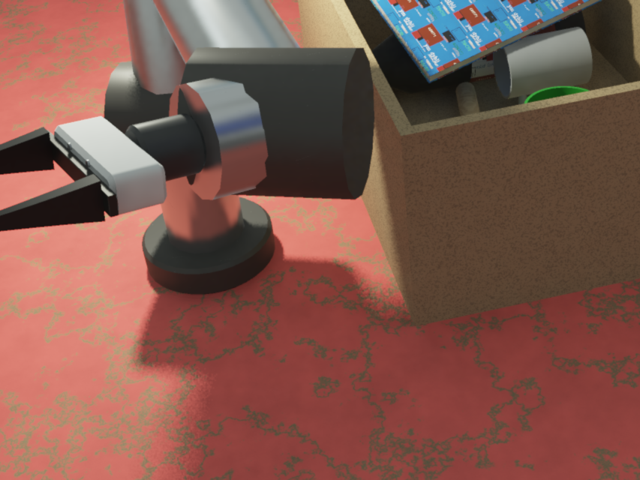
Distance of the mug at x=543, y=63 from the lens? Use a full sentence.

The mug at x=543, y=63 is at a depth of 49.9 inches.

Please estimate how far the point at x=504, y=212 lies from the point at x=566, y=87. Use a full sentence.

The segment joining the point at x=504, y=212 and the point at x=566, y=87 has a length of 10.7 inches.

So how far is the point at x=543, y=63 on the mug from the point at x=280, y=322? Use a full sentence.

The vector from the point at x=543, y=63 on the mug to the point at x=280, y=322 has a length of 18.8 inches.

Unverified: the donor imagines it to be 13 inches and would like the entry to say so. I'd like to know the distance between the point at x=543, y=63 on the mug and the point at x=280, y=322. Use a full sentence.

From the point at x=543, y=63 on the mug to the point at x=280, y=322 it is 18.8 inches.

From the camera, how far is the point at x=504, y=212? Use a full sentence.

In camera coordinates, the point at x=504, y=212 has a depth of 38.3 inches.

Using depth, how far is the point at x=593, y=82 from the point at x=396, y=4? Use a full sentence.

A straight line from the point at x=593, y=82 to the point at x=396, y=4 would be 11.4 inches long.

